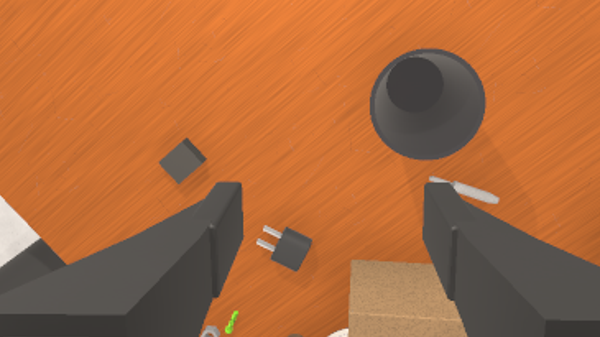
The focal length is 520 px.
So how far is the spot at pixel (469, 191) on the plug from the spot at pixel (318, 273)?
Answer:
Approx. 13.7 cm.
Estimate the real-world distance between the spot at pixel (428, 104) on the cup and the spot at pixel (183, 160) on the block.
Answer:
Approx. 18.8 cm.
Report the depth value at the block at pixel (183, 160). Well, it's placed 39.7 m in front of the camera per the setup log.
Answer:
39.7 m can't be right. It looks like about 39.7 cm.
